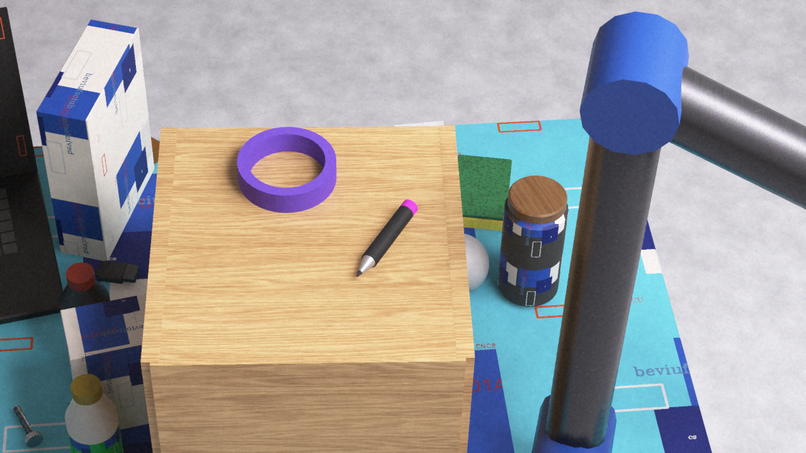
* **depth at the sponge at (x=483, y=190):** 7 ft
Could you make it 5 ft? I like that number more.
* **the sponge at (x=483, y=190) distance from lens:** 7 ft
